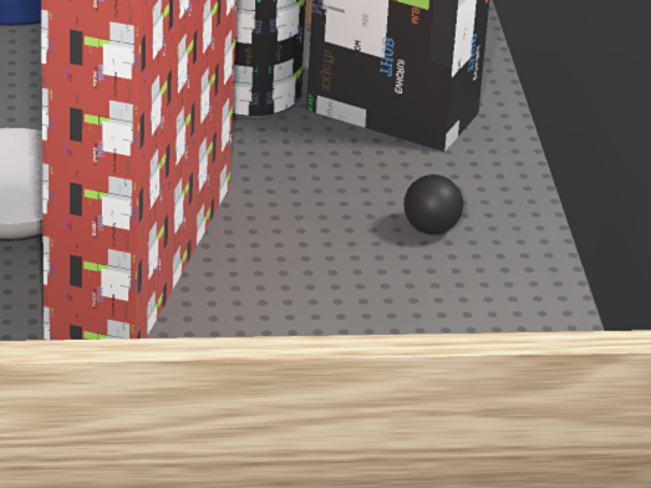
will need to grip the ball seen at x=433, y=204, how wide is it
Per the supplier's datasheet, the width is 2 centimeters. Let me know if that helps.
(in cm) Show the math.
True span ≈ 2.0 cm (as stated)
Answer: 2.0 cm
